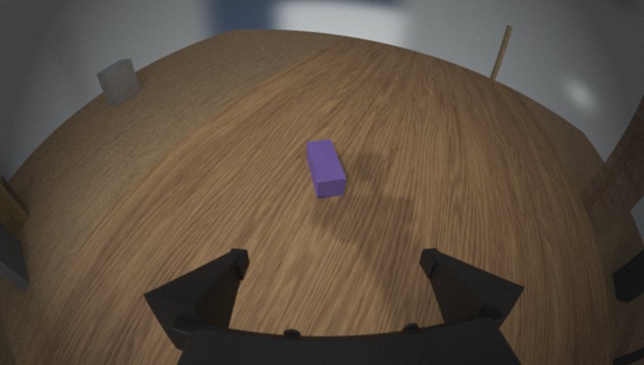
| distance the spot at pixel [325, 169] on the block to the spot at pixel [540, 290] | 46 cm |
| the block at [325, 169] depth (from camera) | 37 cm |
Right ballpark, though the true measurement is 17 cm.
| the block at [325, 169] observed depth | 17 cm |
